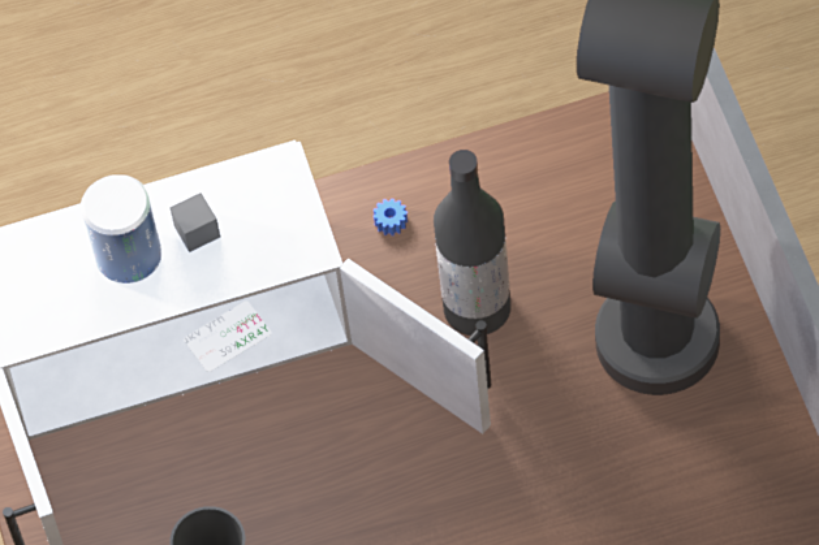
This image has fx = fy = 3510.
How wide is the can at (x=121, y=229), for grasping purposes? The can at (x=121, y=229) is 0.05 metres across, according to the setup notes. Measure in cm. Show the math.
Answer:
True span = 5.0 cm, as given
There's nothing to calculate: the width is 5.0 cm.
